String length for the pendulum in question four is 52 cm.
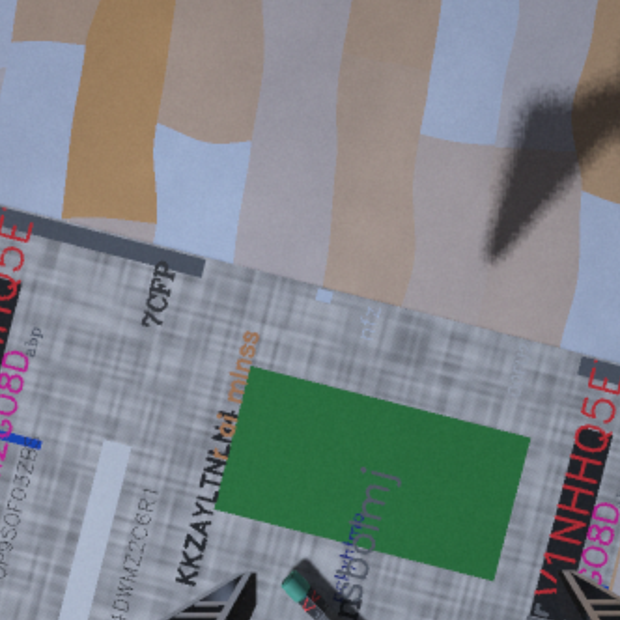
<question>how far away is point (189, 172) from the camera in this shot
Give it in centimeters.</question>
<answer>The range from the camera to point (189, 172) is 28.8 cm.</answer>
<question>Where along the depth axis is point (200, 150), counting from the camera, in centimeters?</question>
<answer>The camera sees point (200, 150) at a depth of 28.7 cm.</answer>
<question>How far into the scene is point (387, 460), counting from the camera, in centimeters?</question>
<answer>Along the camera's viewing axis, point (387, 460) is 27.9 cm out.</answer>
